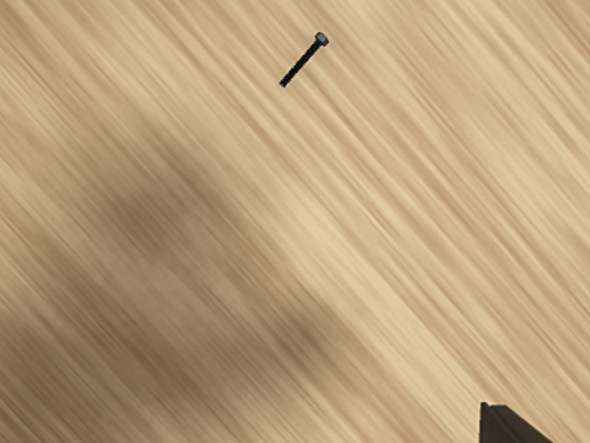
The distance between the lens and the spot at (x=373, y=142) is 183 mm.
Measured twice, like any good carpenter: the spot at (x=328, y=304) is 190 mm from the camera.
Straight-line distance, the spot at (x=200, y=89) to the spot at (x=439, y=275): 115 mm.
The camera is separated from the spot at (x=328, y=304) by 190 mm.
